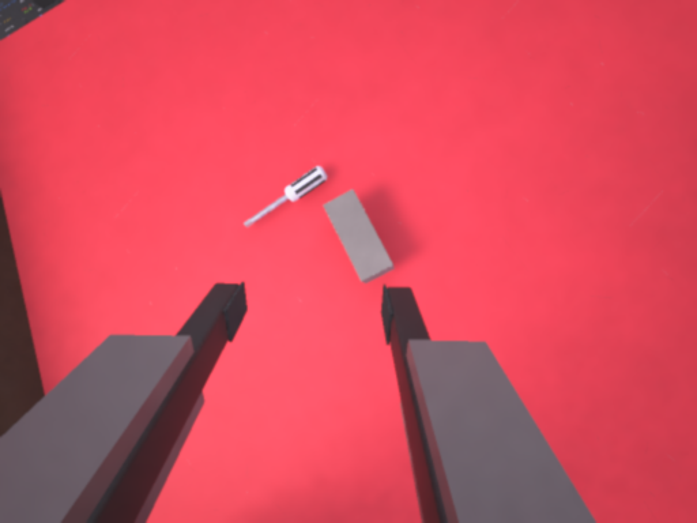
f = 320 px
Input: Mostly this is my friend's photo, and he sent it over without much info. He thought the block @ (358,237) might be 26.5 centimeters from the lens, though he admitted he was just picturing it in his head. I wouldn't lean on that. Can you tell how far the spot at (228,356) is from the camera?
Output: 38.4 centimeters.
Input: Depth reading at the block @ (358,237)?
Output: 33.1 centimeters.
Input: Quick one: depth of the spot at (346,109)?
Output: 39.7 centimeters.
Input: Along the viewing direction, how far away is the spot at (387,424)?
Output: 34.3 centimeters.
